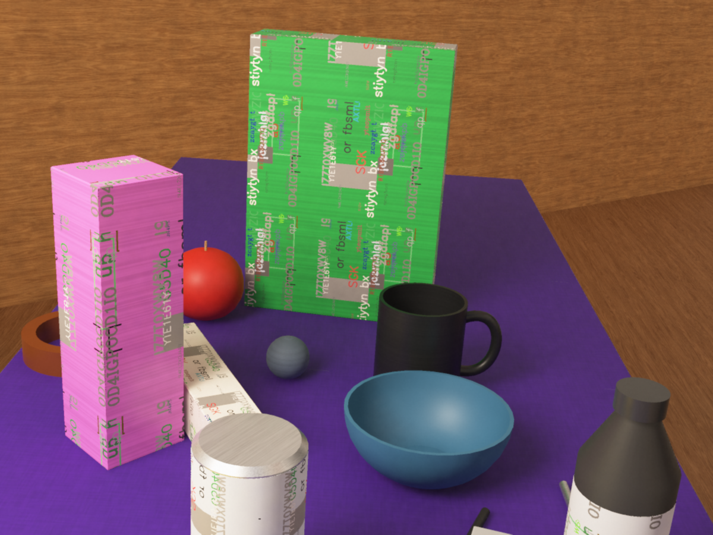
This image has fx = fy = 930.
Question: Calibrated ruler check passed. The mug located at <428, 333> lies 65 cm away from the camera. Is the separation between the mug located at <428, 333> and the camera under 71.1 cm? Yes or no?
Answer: Yes.

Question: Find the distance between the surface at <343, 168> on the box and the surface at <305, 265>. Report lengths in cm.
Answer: Approx. 9.5 cm.

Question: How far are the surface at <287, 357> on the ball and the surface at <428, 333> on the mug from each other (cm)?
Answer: Approx. 11.2 cm.

